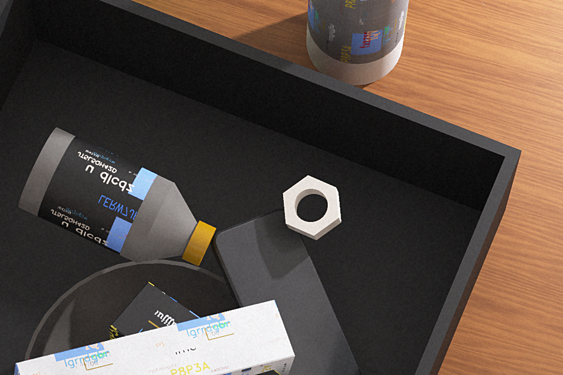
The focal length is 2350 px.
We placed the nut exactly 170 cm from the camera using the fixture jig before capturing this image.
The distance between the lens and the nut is 170 cm.
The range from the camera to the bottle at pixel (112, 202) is 165 cm.
